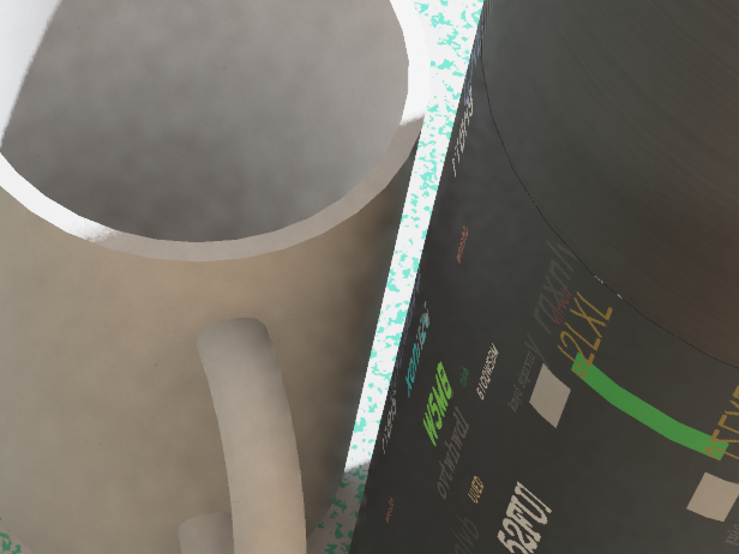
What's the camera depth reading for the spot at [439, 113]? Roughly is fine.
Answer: 45 cm.
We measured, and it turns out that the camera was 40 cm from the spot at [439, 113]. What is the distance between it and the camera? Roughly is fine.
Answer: 40 cm.
